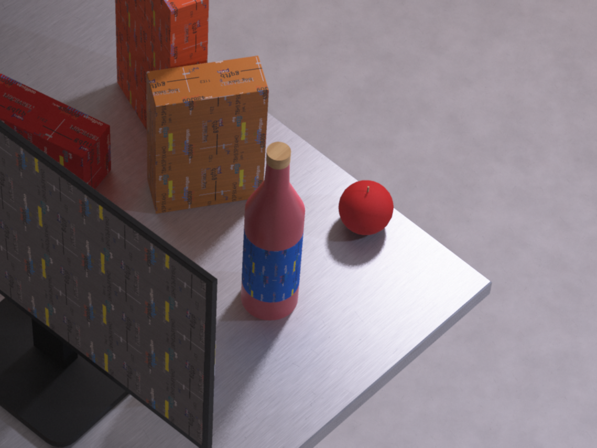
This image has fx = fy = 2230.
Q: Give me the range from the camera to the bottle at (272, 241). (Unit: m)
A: Roughly 2.79 m from the viewpoint.
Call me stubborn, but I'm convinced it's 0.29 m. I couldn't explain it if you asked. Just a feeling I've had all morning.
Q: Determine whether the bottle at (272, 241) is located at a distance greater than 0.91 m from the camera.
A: yes
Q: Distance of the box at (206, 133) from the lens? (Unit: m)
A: The box at (206, 133) sits about 2.92 m away.
